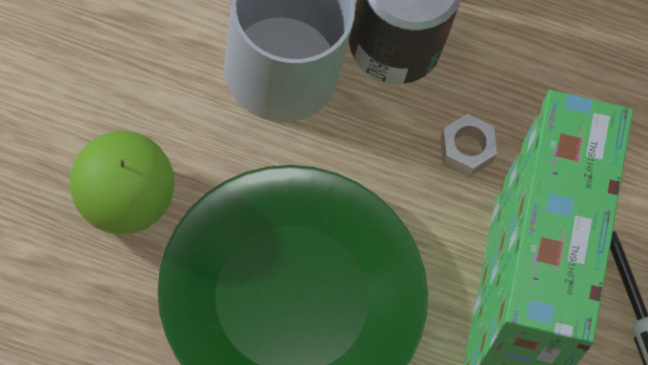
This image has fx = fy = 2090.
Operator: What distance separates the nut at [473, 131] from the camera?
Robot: approximately 1.59 m
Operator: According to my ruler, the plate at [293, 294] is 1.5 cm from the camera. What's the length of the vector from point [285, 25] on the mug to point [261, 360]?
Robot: approximately 0.27 m
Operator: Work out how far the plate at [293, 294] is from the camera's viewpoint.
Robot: Roughly 1.54 m. The 1.5 cm figure must have the wrong number or unit.
